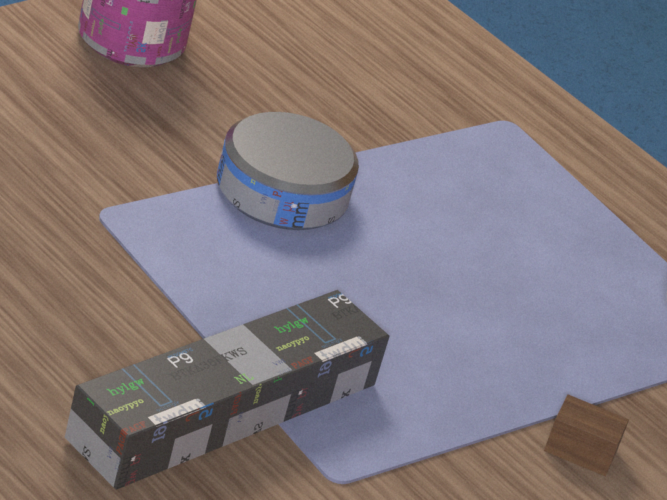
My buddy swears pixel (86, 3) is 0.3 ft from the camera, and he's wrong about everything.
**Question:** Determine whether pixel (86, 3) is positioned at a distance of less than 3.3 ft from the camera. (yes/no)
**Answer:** No.

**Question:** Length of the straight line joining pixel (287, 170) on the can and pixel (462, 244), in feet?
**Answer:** 0.4 ft.

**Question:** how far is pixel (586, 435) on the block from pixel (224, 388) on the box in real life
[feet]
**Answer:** 0.7 ft.

